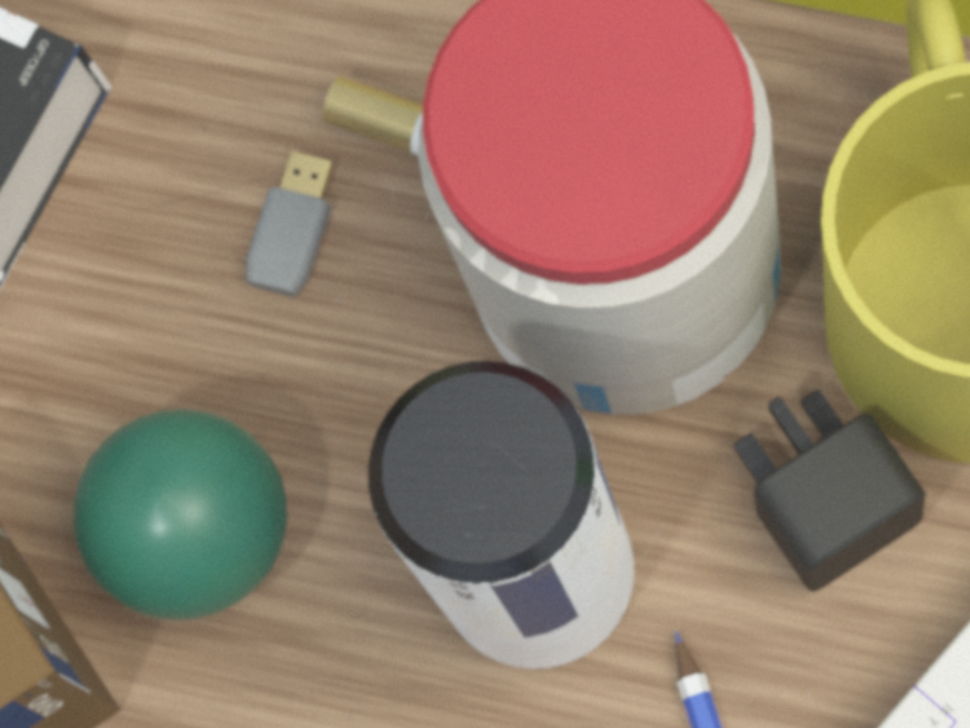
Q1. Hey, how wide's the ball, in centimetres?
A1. 5.5

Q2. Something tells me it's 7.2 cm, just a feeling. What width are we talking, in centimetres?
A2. 5.5

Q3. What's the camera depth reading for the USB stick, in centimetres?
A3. 82.4

